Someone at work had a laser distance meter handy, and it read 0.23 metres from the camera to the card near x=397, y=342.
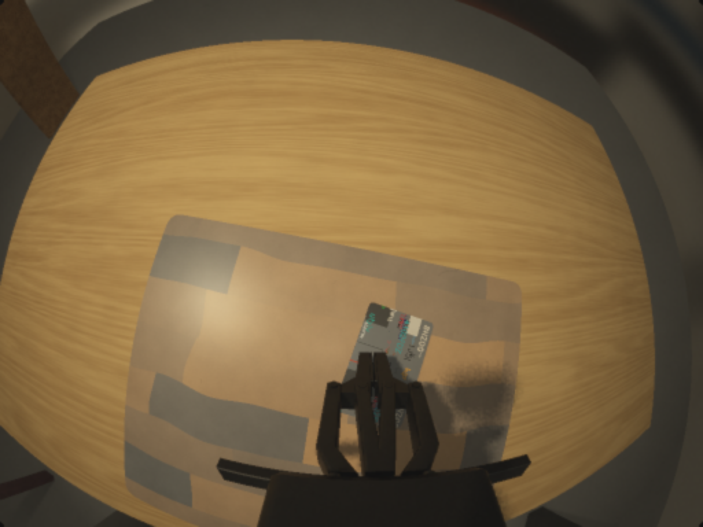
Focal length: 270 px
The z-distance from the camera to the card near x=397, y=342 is 0.23 metres.
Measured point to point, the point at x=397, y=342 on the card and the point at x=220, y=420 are 0.174 metres apart.
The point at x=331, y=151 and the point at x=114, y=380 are 0.341 metres apart.
